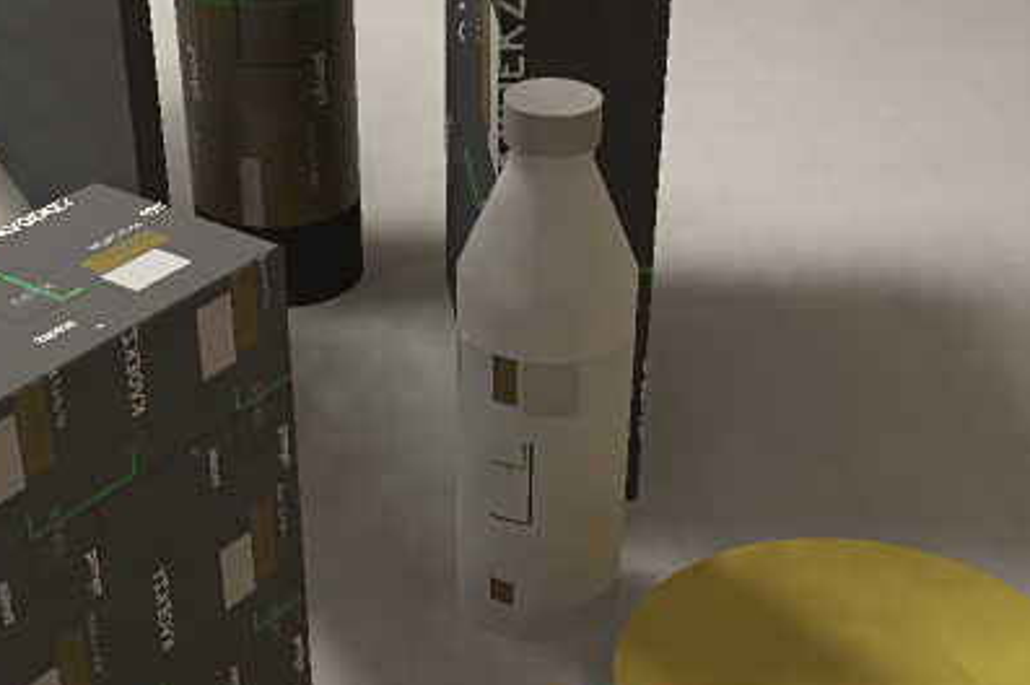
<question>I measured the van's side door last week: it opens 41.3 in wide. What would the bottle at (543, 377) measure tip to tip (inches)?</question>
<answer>7.5 in.</answer>
